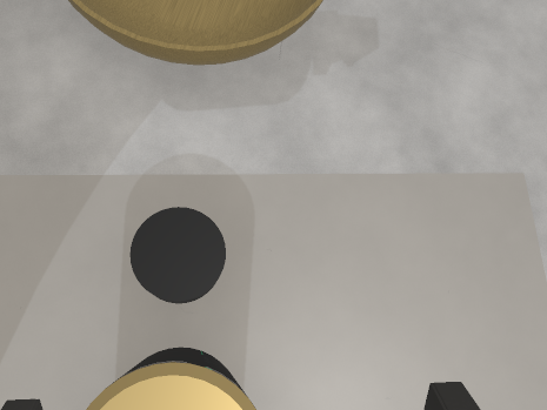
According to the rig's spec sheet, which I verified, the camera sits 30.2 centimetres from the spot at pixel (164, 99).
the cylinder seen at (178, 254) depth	24.5 centimetres
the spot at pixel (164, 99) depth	30.2 centimetres
